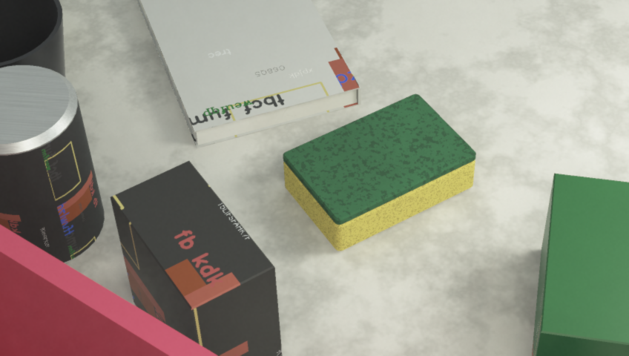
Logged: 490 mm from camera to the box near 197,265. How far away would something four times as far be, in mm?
1960 mm

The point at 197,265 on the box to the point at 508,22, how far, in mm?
Approx. 292 mm

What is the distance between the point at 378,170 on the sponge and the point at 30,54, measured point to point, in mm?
Approx. 176 mm

